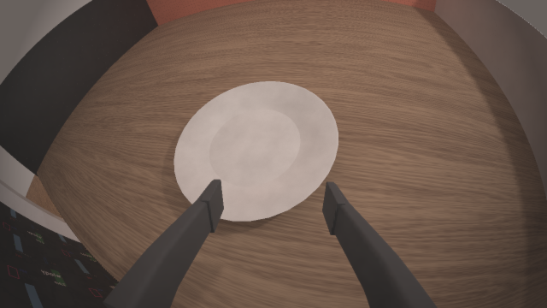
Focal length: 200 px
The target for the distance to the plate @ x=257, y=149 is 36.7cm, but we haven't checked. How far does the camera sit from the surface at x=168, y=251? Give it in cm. 7.4
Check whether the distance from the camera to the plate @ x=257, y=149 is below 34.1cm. Yes.
